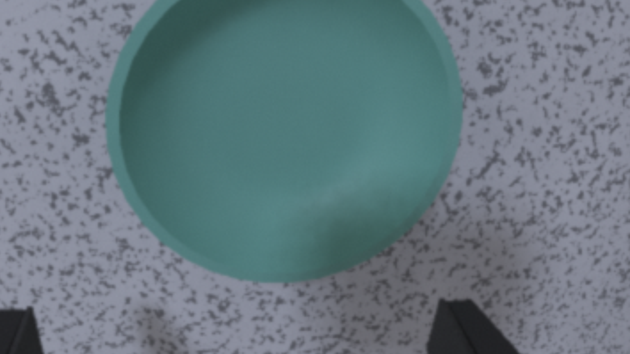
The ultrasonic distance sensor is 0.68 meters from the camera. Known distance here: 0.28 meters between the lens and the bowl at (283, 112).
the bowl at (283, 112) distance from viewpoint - 0.28 meters
